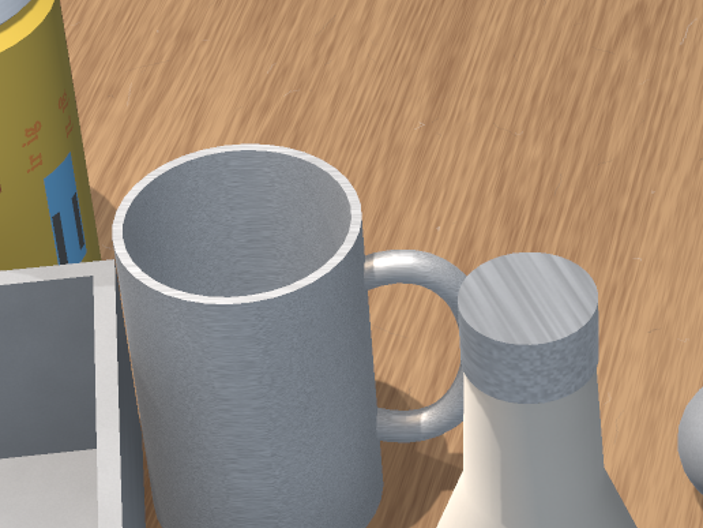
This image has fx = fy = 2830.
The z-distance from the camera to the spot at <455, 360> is 36.7 inches.
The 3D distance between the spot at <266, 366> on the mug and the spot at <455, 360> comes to 5.3 inches.
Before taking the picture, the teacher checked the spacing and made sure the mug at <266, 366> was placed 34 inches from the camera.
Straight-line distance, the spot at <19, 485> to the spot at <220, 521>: 3.3 inches.
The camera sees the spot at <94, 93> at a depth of 44.3 inches.
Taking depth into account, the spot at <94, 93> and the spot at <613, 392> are 10.6 inches apart.
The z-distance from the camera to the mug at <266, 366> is 34 inches.
